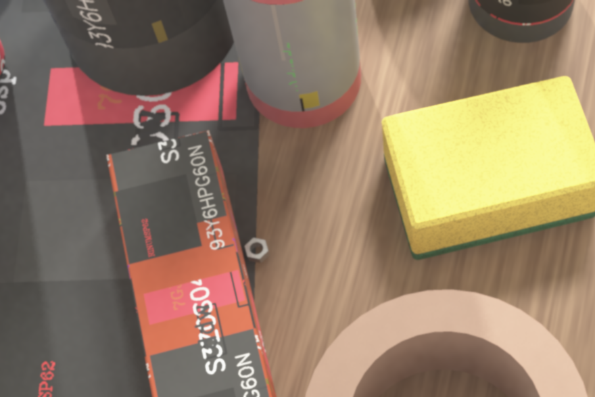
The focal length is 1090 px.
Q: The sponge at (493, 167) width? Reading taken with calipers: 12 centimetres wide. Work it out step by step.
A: Actual size = 12.0 cm (your figure)
No estimate is needed, so the answer is 12.0 cm.
